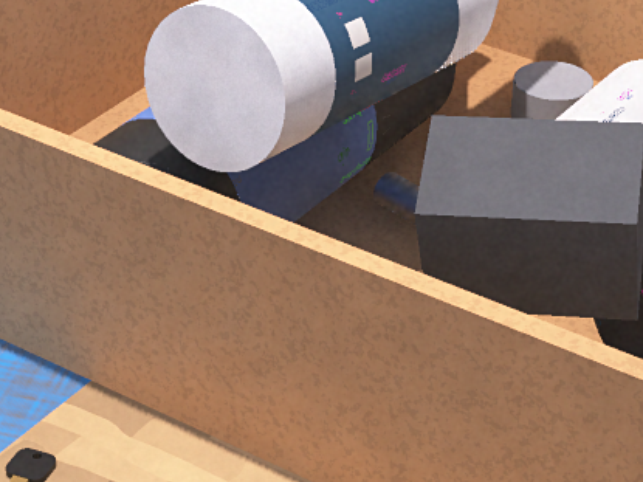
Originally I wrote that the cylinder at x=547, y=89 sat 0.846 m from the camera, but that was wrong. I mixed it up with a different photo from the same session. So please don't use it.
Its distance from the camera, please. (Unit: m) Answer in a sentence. The depth of the cylinder at x=547, y=89 is 1.161 m.
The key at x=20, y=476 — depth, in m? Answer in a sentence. Measured from the camera, the key at x=20, y=476 is 0.909 m away.
